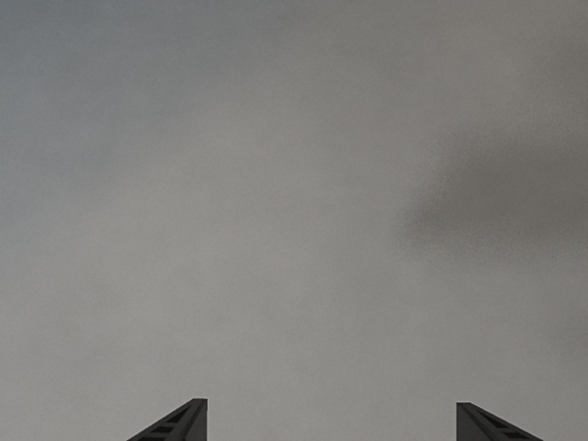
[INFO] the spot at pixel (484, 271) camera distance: 443 millimeters
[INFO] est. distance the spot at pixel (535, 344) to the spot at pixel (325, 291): 188 millimeters
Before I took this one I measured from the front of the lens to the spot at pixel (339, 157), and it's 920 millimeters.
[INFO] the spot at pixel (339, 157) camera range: 920 millimeters
